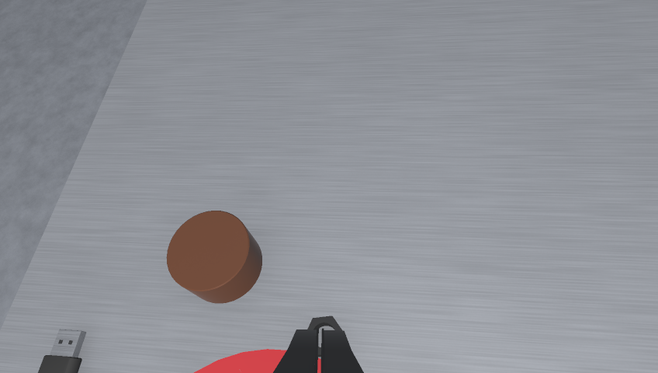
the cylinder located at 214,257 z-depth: 18.7 cm
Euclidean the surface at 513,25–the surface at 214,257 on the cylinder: 24.4 cm
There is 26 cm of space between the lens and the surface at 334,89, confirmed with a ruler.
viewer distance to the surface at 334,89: 26 cm
